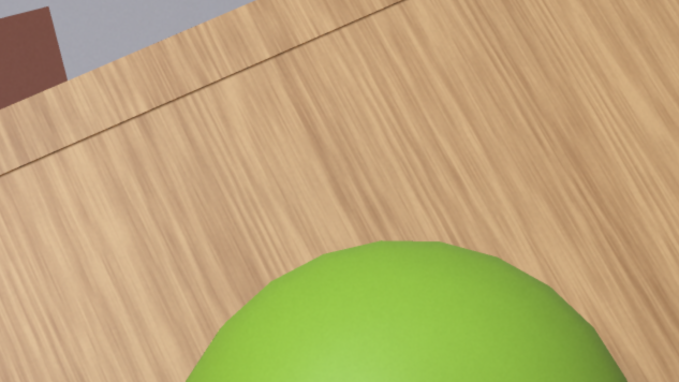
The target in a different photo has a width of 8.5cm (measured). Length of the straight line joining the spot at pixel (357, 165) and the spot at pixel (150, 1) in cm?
56
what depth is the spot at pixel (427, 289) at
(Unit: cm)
19.7
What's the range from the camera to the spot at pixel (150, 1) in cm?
80.8
